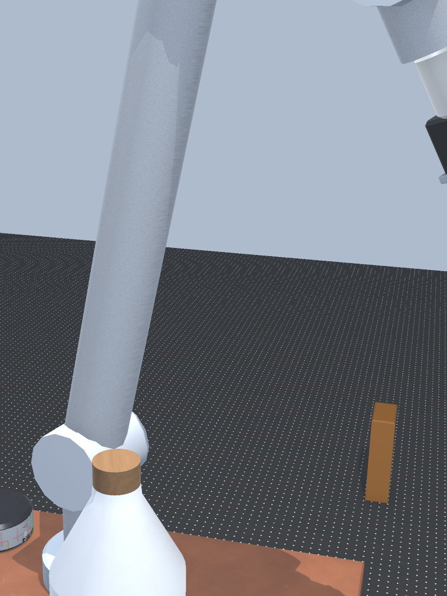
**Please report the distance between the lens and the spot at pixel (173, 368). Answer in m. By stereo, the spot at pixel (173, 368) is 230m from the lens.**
It looks closer to 3.648m, so I'd double-check that 230m.

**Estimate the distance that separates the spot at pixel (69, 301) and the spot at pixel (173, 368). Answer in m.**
My estimate is 0.993m.

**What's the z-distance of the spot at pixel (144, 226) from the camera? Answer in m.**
It's about 0.764m away.

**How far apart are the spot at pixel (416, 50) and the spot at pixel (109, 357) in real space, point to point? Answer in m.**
0.399m

